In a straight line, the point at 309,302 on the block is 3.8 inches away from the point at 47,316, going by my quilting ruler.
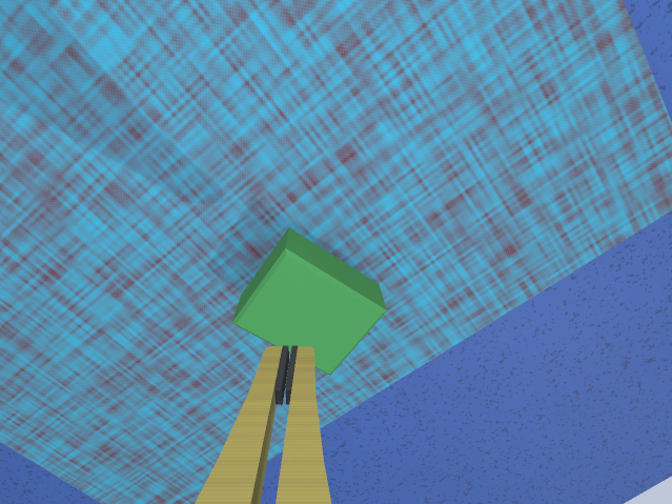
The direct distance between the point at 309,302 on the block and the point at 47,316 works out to 3.8 inches.
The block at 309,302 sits 4.8 inches from the camera.
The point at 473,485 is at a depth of 7.5 inches.
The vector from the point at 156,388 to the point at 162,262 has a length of 2.2 inches.
